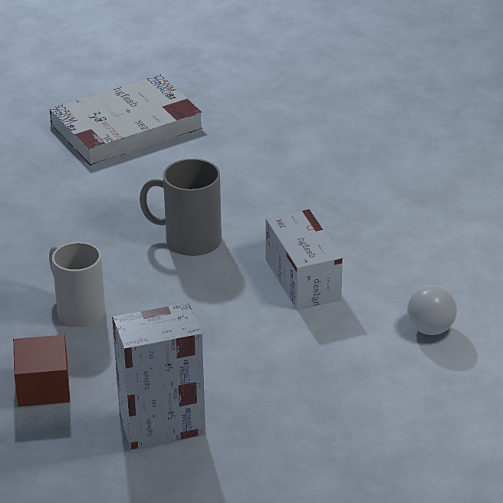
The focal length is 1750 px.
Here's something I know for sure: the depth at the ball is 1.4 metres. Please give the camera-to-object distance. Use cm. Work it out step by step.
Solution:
Distance from the camera = 140.0 cm (from the question)
Answer: 140.0 cm
